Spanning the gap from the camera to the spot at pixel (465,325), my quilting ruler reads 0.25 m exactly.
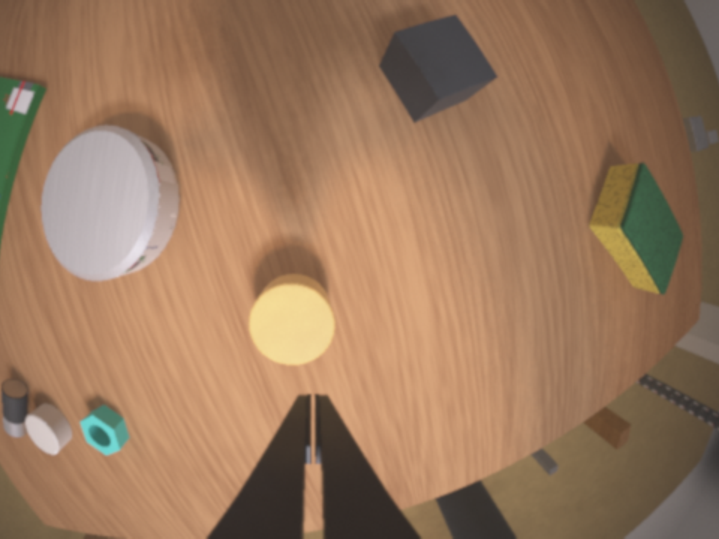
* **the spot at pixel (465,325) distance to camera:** 0.25 m
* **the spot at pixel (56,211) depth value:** 0.149 m
